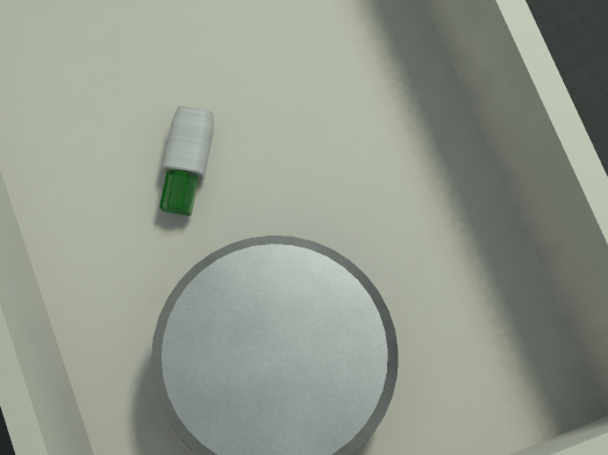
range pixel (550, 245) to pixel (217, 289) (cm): 12
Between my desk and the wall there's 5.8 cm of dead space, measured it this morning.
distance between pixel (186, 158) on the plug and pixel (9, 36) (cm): 9
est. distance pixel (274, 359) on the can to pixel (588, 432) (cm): 11
